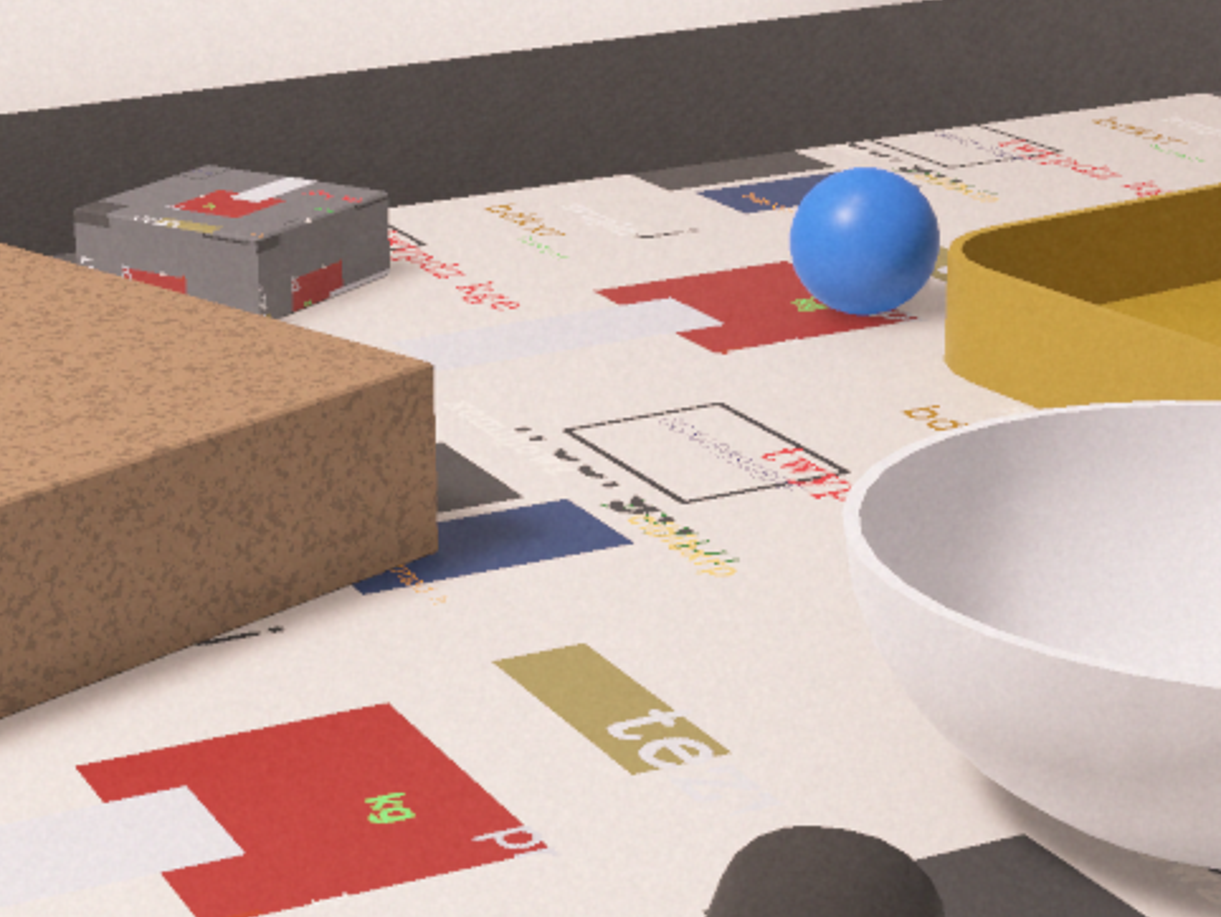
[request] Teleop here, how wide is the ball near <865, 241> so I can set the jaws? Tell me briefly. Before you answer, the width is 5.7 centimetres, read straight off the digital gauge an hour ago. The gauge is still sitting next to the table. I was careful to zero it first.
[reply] The width of the ball near <865, 241> is 5.7 centimetres.
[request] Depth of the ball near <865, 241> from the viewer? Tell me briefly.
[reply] The ball near <865, 241> has a depth from the camera of 112.2 centimetres.
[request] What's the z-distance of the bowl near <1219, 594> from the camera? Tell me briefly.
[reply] The depth of the bowl near <1219, 594> is 80.2 centimetres.
